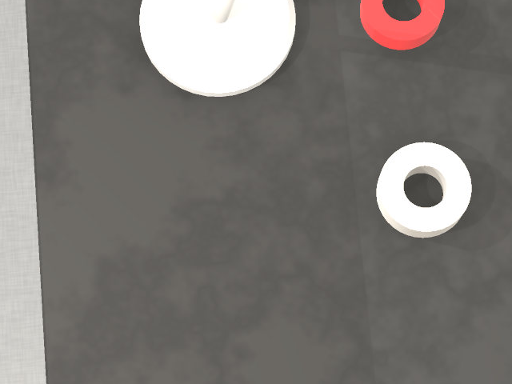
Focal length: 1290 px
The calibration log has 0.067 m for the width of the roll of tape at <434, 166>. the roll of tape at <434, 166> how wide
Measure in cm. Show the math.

Physical size ≈ 6.7 cm, as given
No estimate is needed, so the answer is 6.7 cm.
